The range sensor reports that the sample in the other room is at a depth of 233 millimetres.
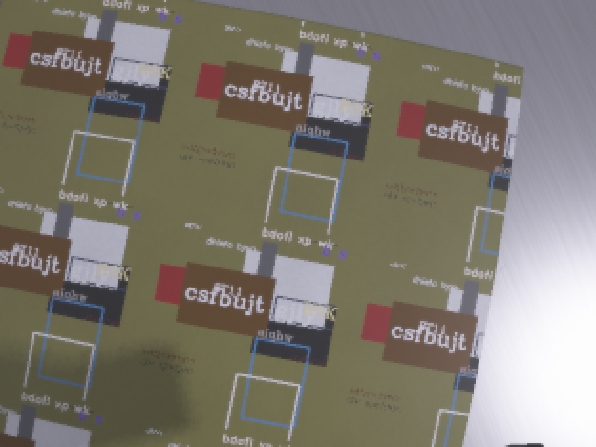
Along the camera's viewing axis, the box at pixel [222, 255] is 205 millimetres out.
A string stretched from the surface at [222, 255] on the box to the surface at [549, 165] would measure 110 millimetres.
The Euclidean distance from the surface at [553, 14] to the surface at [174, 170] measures 136 millimetres.
